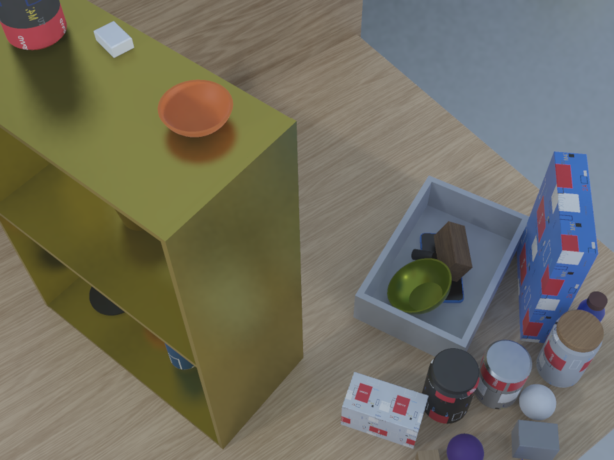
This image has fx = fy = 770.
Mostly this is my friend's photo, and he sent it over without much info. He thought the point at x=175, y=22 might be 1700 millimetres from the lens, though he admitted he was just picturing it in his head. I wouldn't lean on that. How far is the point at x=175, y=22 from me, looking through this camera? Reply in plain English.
Seen from the camera, the point at x=175, y=22 lies at a depth of 1442 millimetres.
